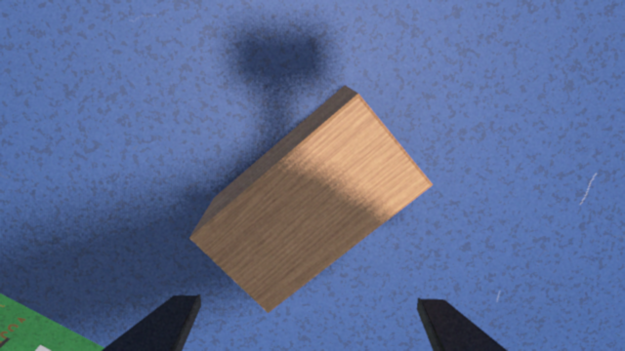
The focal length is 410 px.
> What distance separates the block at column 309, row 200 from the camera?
17.8 cm
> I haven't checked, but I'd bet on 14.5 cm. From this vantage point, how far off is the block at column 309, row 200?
17.8 cm
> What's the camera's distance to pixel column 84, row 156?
22.8 cm
